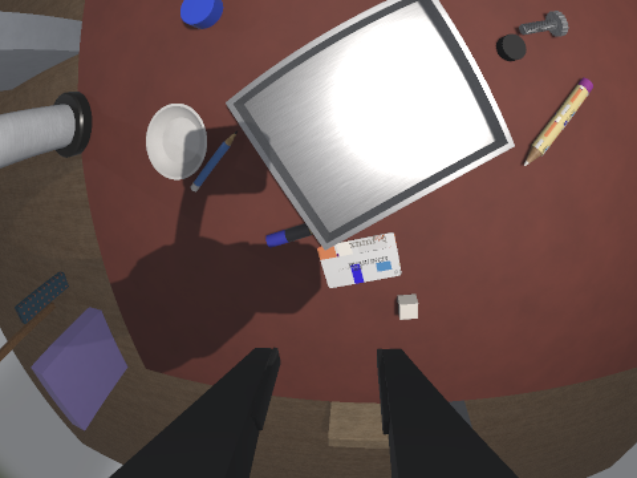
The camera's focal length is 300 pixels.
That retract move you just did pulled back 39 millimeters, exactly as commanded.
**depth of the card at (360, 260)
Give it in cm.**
33.4cm

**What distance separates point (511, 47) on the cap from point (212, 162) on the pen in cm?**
32.3cm

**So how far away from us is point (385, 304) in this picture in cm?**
35.4cm

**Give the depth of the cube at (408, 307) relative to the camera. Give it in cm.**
32.6cm

